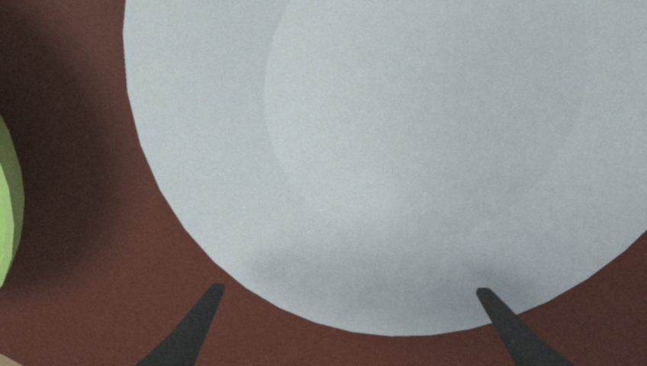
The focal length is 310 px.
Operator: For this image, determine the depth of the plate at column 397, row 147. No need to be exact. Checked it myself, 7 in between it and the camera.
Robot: 7 in.
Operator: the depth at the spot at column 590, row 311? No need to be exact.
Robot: 9 in.
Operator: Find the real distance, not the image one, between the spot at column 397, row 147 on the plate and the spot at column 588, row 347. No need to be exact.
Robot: 9 in.
